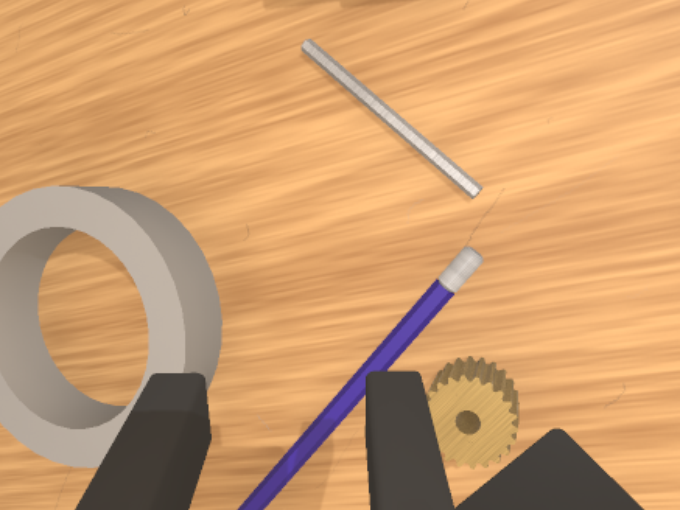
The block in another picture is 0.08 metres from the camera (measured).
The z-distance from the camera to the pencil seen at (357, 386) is 0.19 metres.
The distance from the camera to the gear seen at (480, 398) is 0.16 metres.
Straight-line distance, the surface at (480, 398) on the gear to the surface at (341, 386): 0.05 metres.
